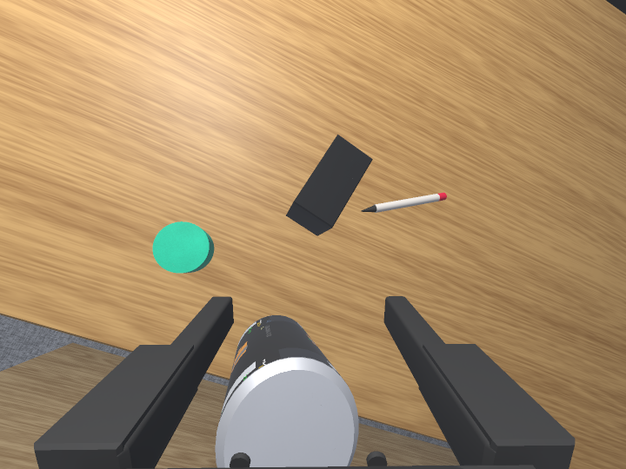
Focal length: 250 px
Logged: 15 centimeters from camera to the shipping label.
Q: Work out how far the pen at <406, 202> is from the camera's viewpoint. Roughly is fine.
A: About 27 centimeters.
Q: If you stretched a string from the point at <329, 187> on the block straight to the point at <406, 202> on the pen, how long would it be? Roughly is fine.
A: About 11 centimeters.
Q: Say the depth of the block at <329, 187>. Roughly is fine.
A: About 20 centimeters.
